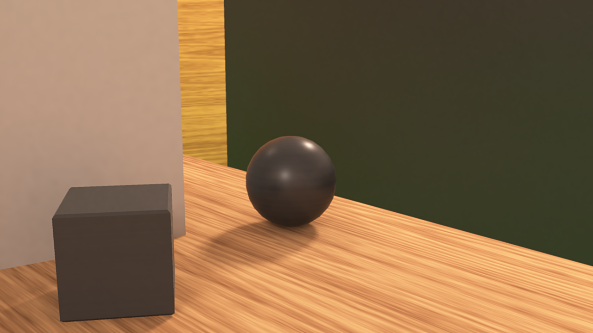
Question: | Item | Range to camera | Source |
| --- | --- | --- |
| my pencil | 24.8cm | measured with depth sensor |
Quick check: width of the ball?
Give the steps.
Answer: Distance from the camera ≈ 37.4 cm
Edges: (245, 181), (336, 181)
Span in pixels = 336 − 245 = 91 px
Focal length ≈ 710 px
Actual span = distance from the camera × span in pixels / focal length = 37.4 × 91 / 710 = 4.8 cm
